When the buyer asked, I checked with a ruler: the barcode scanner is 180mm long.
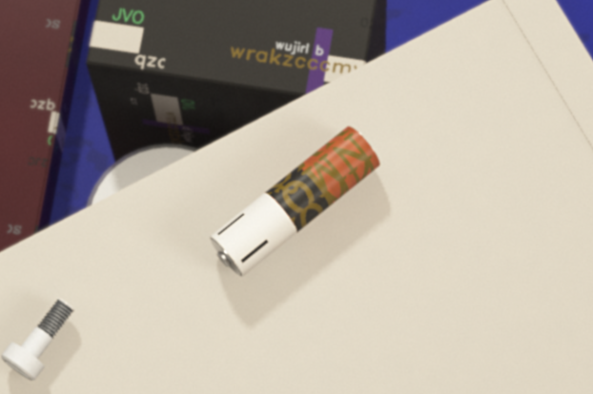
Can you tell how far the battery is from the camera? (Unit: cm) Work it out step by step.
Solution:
True size ≈ 5.2 cm
Opposite edges: (221, 260), (367, 142)
Size in the image = sqrt((367 - 221)^2 + (260 - 142)^2) = 188 px
Focal length ≈ 2630 px
Depth = focal length * true size / size in the image = 2630 * 5.2 / 188 = 72.7 cm
